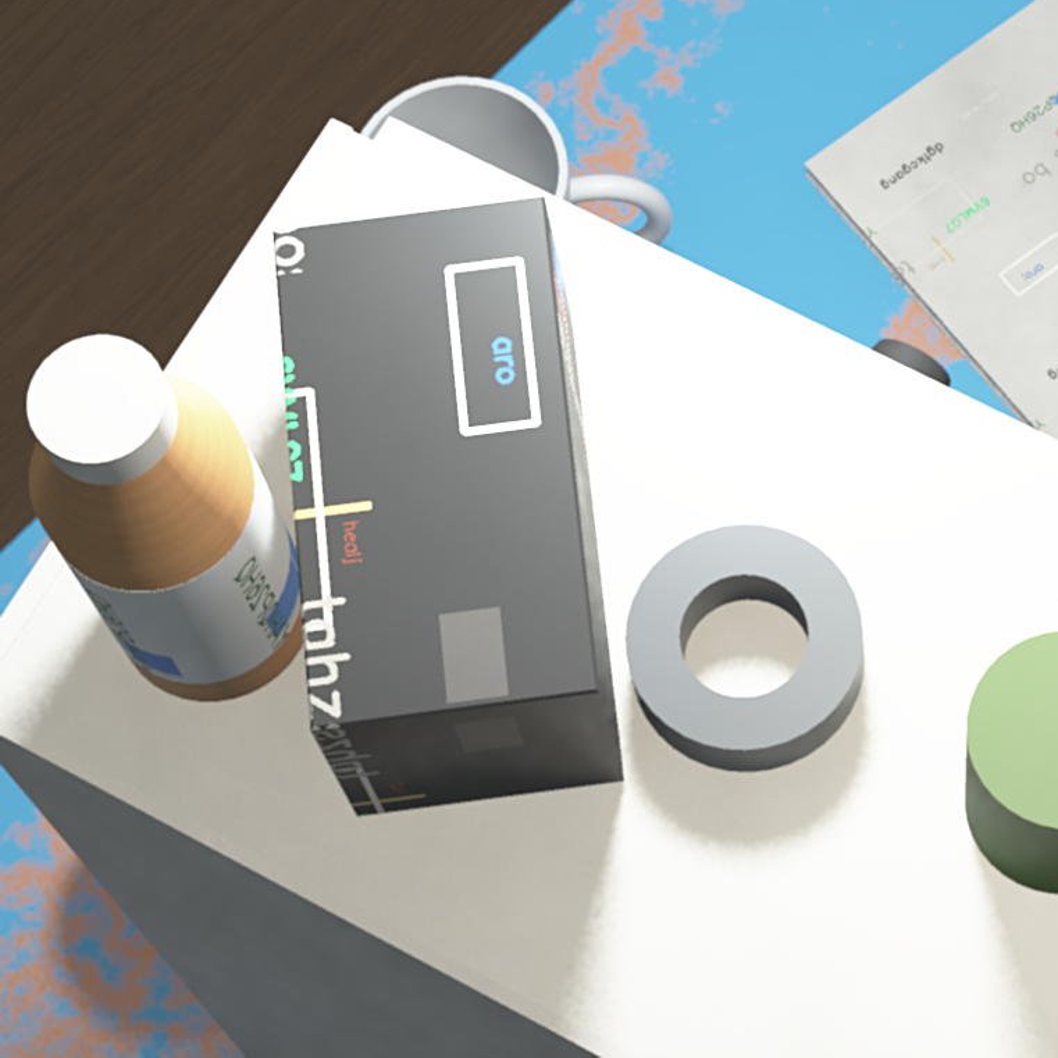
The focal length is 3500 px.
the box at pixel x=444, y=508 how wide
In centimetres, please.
7 cm
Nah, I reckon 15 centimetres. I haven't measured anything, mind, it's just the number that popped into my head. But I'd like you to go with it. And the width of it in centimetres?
7 cm
